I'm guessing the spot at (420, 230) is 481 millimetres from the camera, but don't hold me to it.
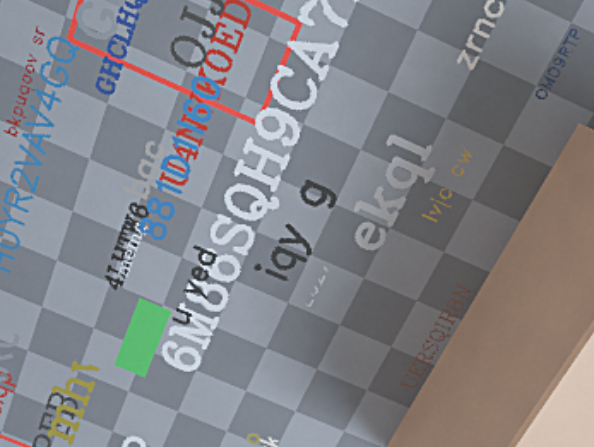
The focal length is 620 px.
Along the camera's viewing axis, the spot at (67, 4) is 226 millimetres out.
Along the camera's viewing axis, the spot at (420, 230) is 241 millimetres out.
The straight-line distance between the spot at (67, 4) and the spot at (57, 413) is 177 millimetres.
